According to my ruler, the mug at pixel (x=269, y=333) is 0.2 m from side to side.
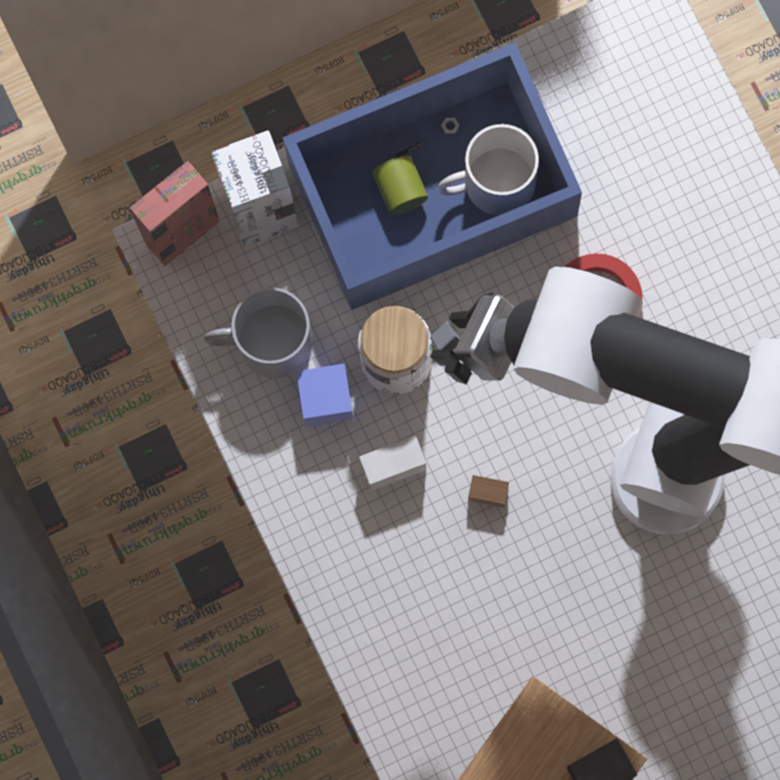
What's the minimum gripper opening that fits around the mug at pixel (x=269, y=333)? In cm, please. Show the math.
Real size ~ 20.0 cm, as given
There's nothing to calculate: the width is 20.0 cm.
